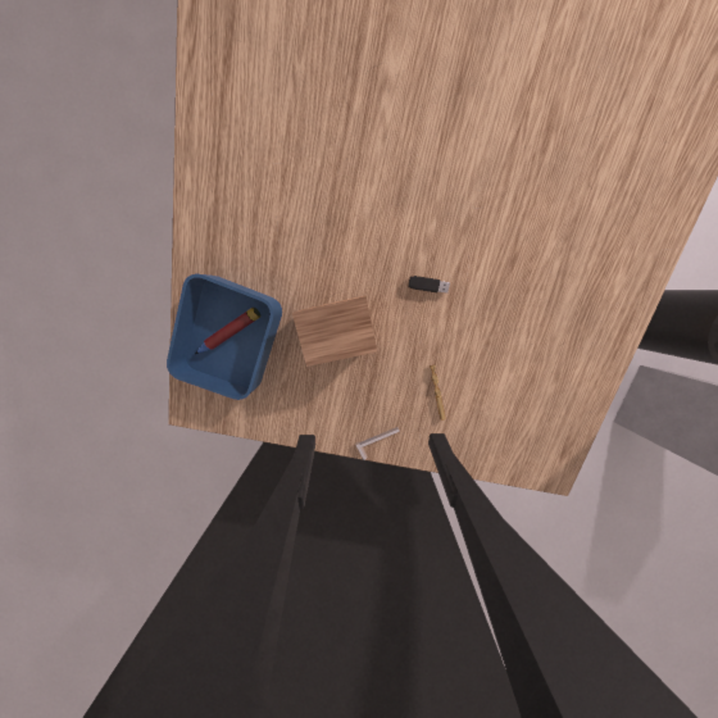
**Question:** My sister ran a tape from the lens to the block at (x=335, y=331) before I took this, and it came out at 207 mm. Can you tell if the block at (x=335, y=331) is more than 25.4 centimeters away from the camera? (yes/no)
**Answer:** no

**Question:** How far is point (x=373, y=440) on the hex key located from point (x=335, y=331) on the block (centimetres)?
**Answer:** around 12.6 centimeters

